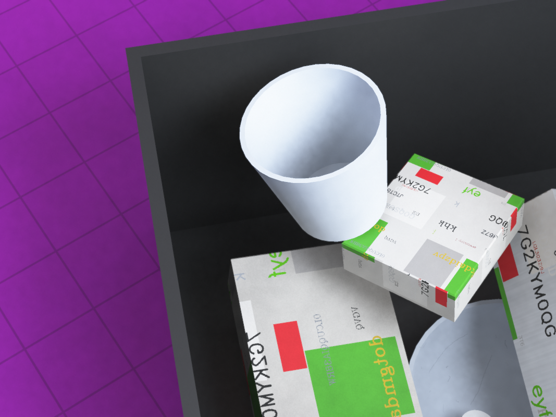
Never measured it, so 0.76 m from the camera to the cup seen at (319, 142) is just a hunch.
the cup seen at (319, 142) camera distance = 0.672 m.
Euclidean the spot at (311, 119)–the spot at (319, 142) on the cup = 0.02 m.
